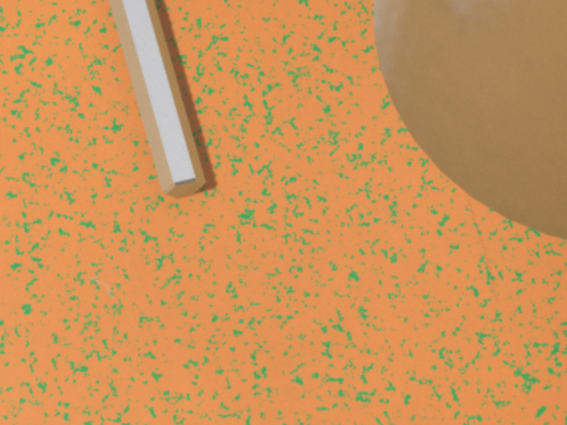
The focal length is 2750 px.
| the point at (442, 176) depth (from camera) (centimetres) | 50 |
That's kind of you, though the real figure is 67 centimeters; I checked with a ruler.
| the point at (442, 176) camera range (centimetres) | 67 |
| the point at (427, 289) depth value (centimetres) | 66 |
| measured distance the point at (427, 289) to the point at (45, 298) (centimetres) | 9 |
